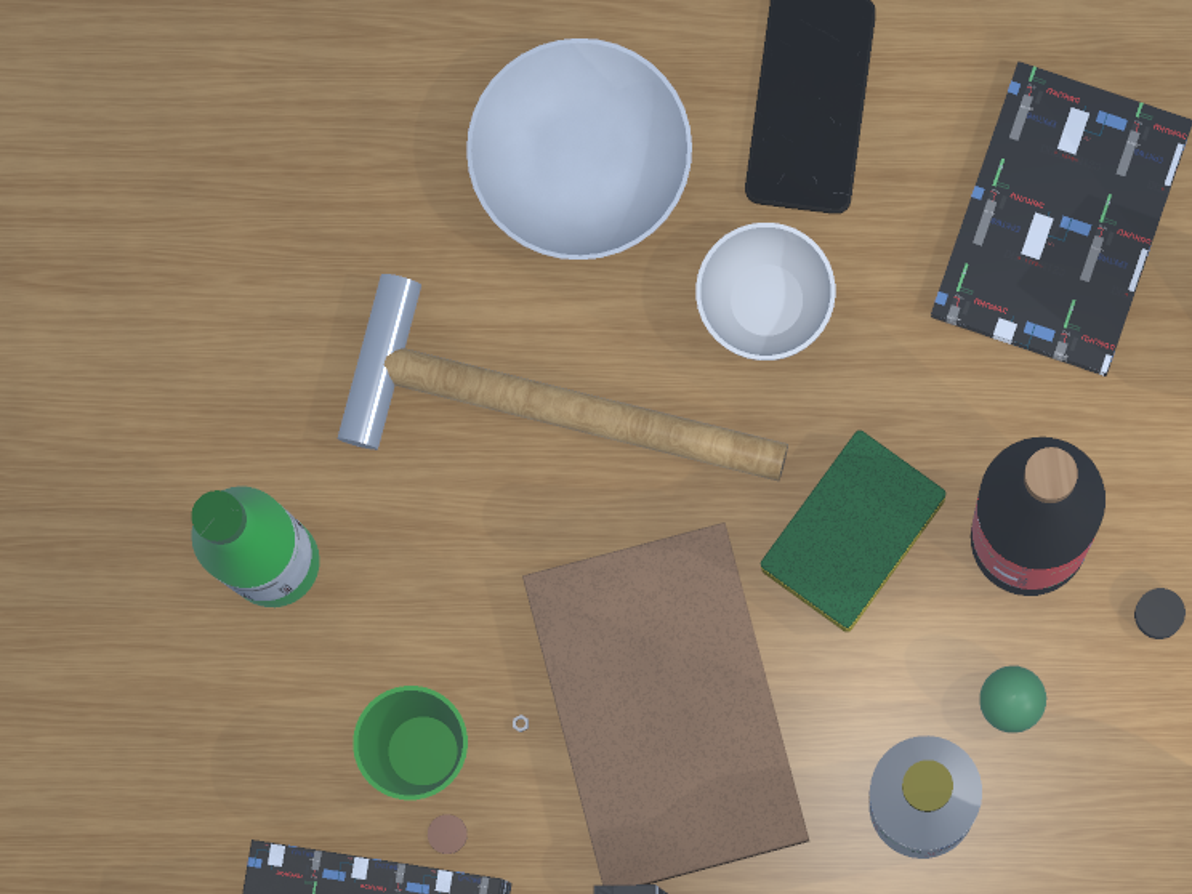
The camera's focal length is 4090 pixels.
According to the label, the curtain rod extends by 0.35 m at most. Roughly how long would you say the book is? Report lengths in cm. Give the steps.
Distance from the camera ≈ 263.5 cm
Edge pixels: (1018, 347), (1105, 90)
Apparent span = sqrt((1105 - 1018)^2 + (347 - 90)^2) = 271 px
Real span = distance from the camera * apparent span / focal length = 263.5 * 271 / 4090 = 17.5 cm
